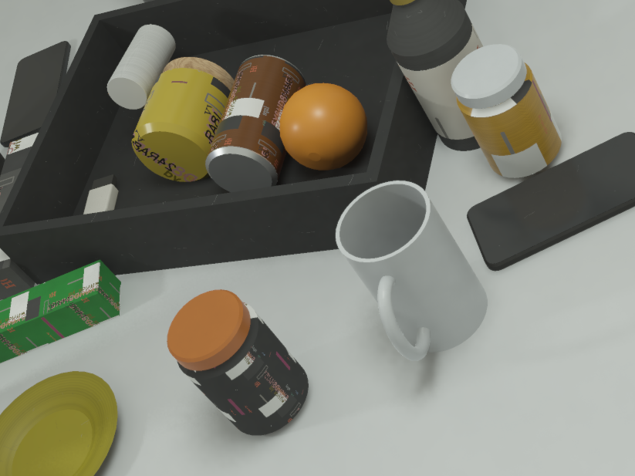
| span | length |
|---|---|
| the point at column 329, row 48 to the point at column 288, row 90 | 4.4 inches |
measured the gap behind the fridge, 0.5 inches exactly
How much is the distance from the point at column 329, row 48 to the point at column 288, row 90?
4.4 inches.
